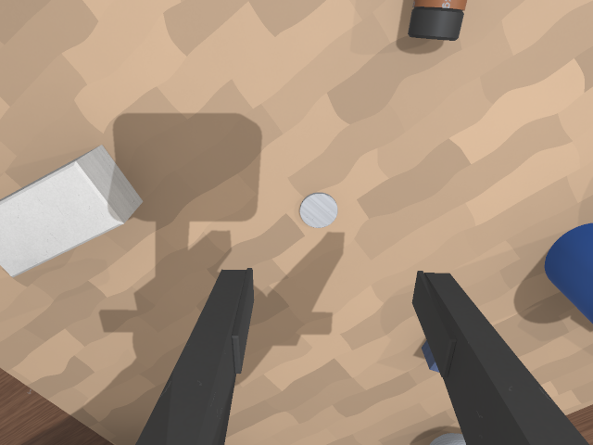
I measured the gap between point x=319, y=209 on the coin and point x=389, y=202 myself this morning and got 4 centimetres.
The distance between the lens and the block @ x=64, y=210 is 19 centimetres.
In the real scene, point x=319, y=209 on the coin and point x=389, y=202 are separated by 4 centimetres, point to point.
